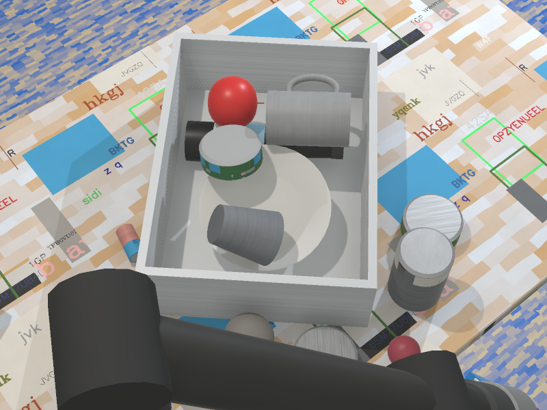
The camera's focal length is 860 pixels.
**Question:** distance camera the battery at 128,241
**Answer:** about 120.1 centimeters

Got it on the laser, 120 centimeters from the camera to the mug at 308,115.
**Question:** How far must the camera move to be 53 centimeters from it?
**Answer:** 67 centimeters

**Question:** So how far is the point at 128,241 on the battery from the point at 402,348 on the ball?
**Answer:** about 41.2 centimeters

